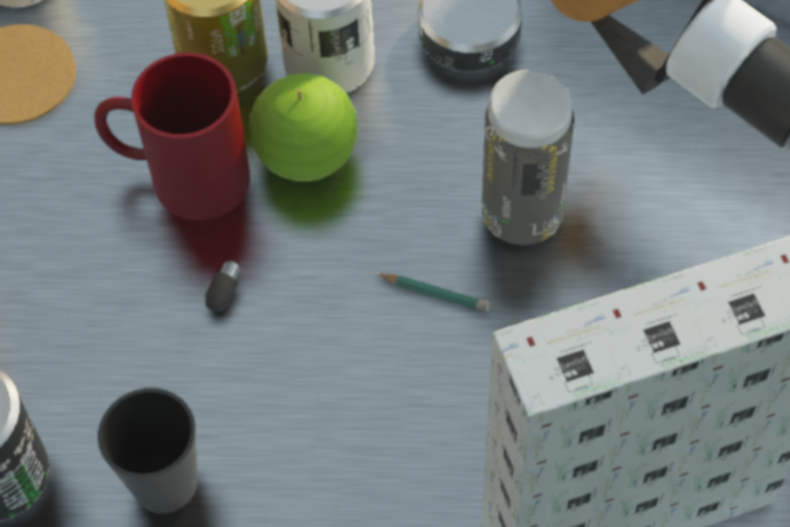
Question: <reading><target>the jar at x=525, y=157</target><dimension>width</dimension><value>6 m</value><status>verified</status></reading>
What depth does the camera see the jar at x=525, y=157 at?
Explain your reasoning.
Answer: 6 m can't be right, so I'll go by the picture.
True size ~ 6.2 cm
Opposite edges: (483, 155), (569, 159)
Apparent size = sqrt((569 - 483)**2 + (159 - 155)**2) = 86 px
Focal length ~ 1690 px
Depth = focal length * true size / apparent size = 1690 * 6.2 / 86 = 121.8 cm
